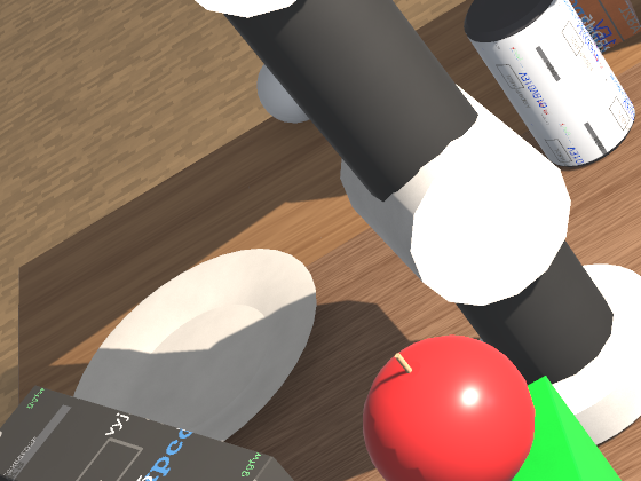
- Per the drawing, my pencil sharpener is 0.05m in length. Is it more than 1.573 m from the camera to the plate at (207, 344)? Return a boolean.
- false
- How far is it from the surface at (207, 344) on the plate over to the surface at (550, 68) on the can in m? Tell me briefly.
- I get 0.317 m.
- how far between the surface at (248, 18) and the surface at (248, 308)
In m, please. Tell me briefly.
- Just about 0.448 m.
